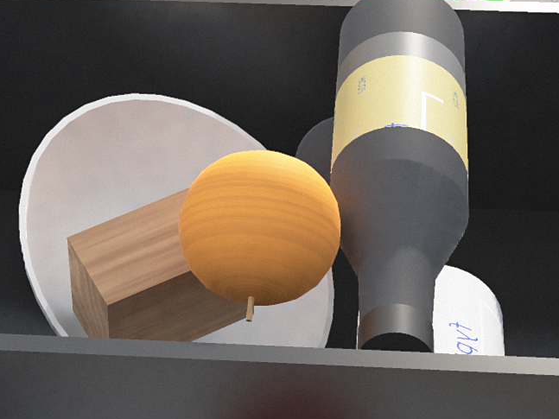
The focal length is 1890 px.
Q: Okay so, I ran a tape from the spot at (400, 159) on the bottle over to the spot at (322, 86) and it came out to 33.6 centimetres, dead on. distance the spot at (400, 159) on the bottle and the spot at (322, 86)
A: According to the information above, 33.6 centimetres.
